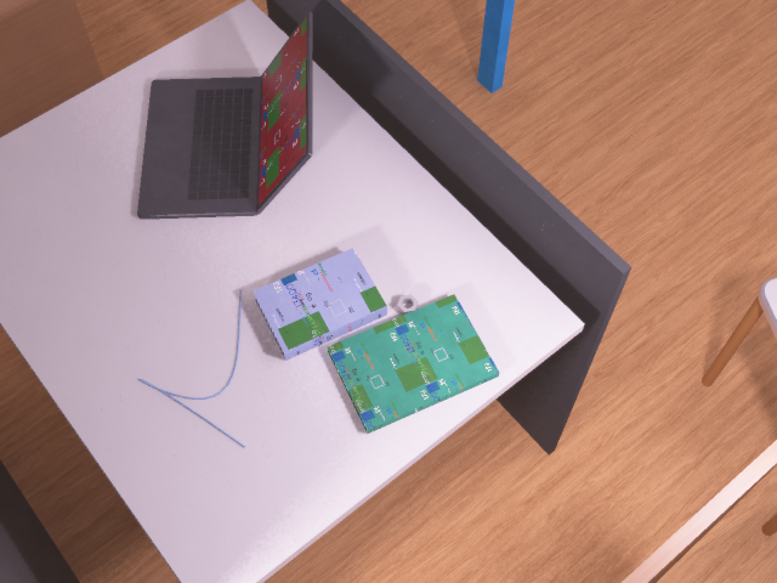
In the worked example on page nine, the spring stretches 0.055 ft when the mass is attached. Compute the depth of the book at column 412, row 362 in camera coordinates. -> 5.3 ft.
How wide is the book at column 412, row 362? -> 0.5 ft.
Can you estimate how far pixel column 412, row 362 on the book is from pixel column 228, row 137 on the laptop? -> 1.9 ft.
